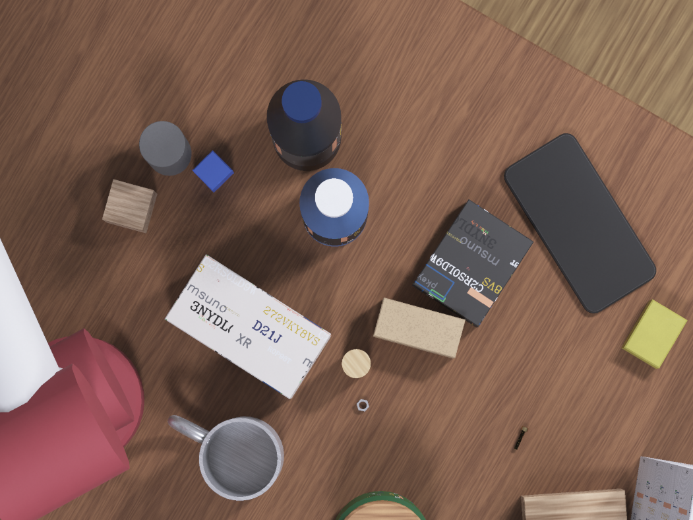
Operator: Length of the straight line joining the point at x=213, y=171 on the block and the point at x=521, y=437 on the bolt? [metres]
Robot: approximately 0.35 metres
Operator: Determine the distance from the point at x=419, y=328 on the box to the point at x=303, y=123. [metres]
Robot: approximately 0.25 metres
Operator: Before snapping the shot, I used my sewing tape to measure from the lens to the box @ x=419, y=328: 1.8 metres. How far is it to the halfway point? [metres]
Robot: 0.9 metres
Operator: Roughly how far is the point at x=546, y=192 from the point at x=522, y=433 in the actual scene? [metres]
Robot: approximately 0.21 metres
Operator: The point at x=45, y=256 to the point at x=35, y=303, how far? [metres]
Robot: approximately 0.04 metres
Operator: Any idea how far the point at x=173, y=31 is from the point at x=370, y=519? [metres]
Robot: approximately 0.47 metres
